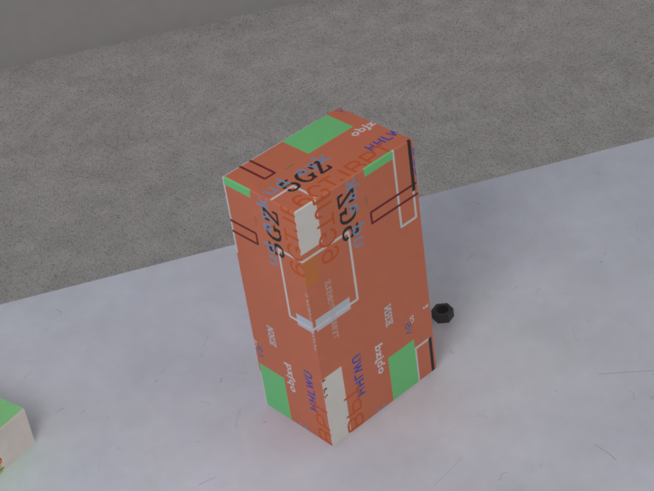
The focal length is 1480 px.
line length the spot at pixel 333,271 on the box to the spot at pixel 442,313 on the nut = 6.7 inches
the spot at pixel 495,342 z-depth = 37.6 inches
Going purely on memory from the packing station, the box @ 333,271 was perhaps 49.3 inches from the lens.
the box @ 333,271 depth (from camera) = 32.9 inches
